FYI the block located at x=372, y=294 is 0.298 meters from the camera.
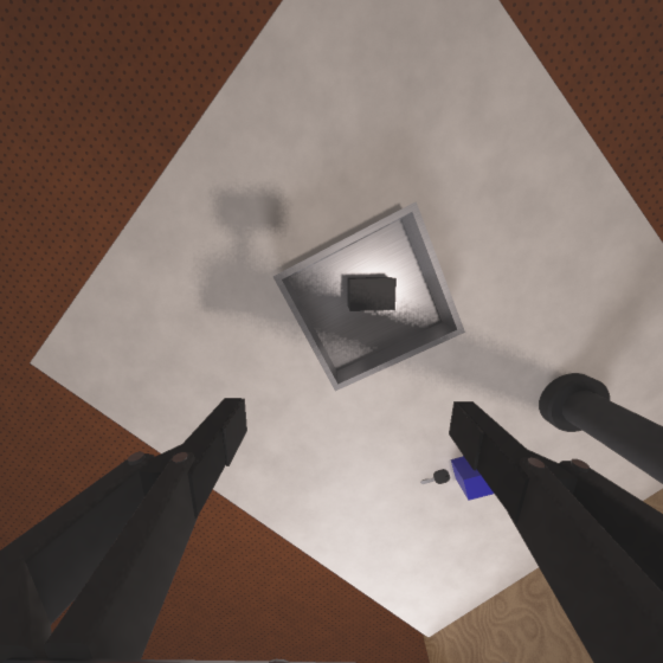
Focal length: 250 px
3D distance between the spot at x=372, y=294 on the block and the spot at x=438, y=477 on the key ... 0.335 meters
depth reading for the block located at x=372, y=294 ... 0.298 meters
